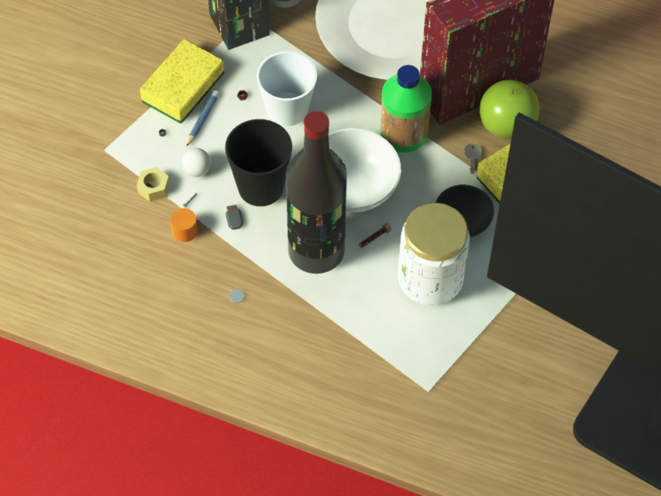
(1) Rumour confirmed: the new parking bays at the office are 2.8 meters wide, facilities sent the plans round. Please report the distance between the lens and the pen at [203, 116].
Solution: 2.38 meters
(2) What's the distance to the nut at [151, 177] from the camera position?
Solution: 2.33 meters
